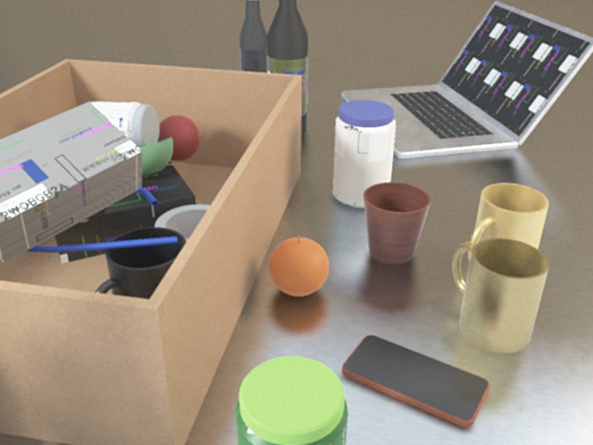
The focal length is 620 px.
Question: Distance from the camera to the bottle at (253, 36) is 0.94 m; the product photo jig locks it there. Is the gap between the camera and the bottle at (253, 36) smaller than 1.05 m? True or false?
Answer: true

